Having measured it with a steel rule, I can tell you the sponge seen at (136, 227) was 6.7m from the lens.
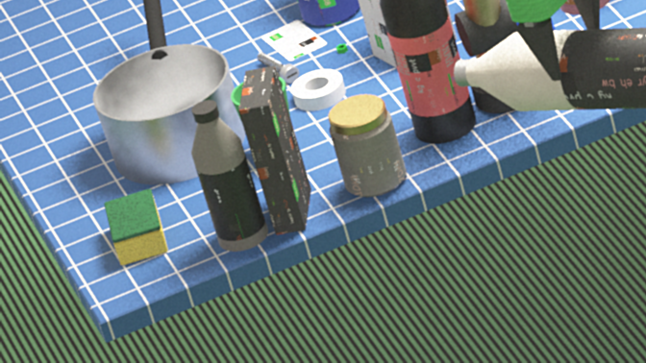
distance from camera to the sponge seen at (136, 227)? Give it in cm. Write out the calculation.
Distance = 670.0 cm (from the question)
There's nothing to calculate: the depth is 670.0 cm.
